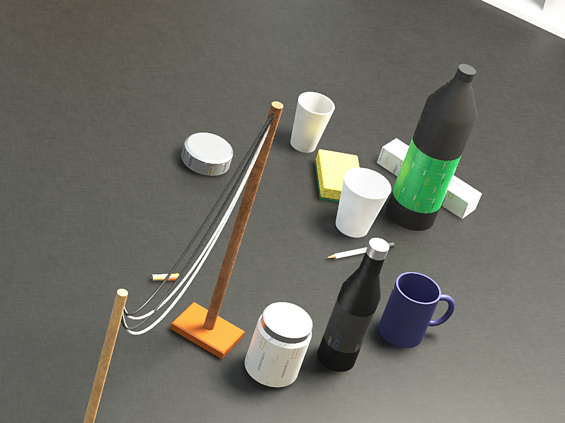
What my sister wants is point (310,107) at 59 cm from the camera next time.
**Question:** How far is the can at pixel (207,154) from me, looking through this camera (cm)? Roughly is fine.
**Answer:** Approximately 265 cm.

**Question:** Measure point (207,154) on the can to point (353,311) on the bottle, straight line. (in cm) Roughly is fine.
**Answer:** Approximately 49 cm.

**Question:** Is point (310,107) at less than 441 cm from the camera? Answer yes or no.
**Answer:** Yes.

